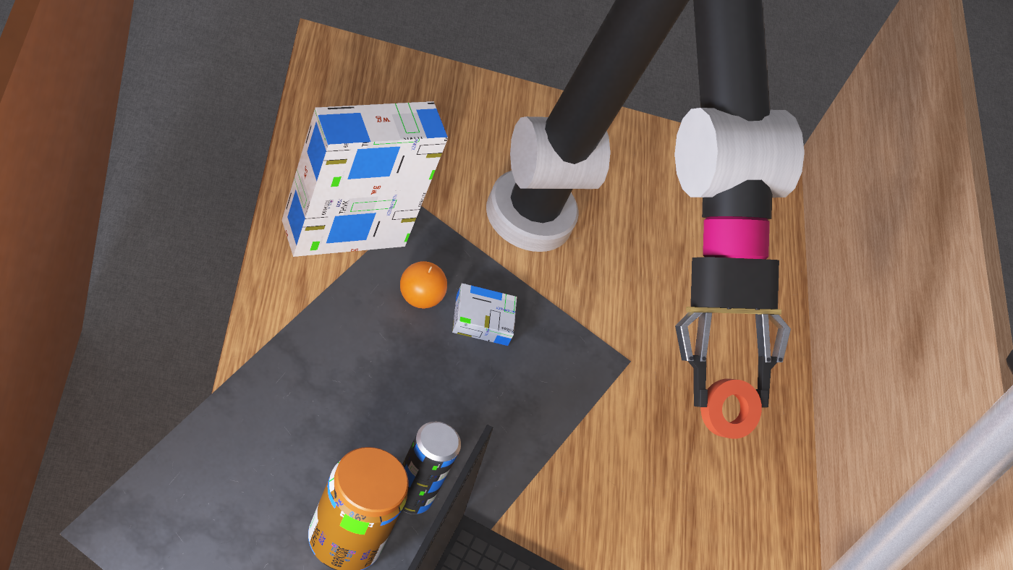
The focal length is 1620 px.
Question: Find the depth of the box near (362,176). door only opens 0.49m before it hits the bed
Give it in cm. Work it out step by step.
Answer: Real size ≈ 17.8 cm
Opposite edges: (293, 182), (432, 175)
Apparent size = √((432 − 293)² + (182 − 175)²) = 139 px
Distance from the camera = focal length × real size ÷ apparent size = 1620 × 17.8 ÷ 139 = 207.5 cm
